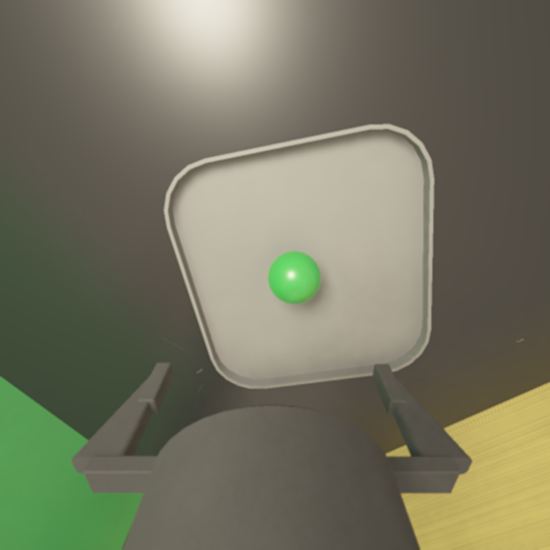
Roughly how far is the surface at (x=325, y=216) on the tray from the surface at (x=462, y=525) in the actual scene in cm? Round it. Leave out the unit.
55
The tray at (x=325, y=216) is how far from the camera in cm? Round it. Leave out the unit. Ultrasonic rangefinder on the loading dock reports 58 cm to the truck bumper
22
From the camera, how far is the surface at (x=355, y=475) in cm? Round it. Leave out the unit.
7
